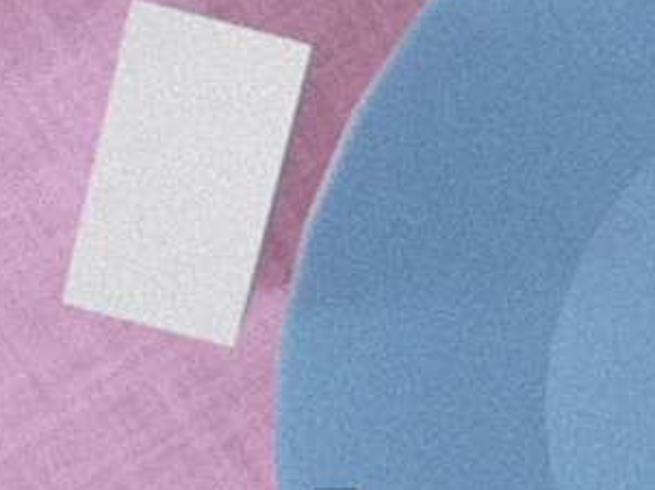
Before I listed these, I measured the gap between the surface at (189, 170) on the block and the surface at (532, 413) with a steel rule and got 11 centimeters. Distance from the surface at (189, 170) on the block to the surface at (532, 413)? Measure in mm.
110 millimetres
